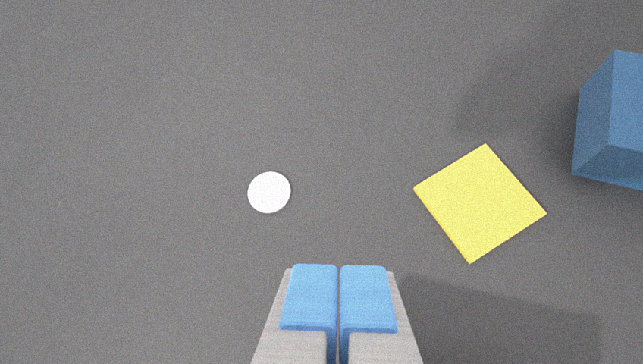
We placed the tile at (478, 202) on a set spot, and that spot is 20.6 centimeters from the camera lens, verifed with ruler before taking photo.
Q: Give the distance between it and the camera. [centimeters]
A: 20.6
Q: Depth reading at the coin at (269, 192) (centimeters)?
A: 21.8
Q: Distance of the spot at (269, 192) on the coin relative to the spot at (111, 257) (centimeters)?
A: 8.9
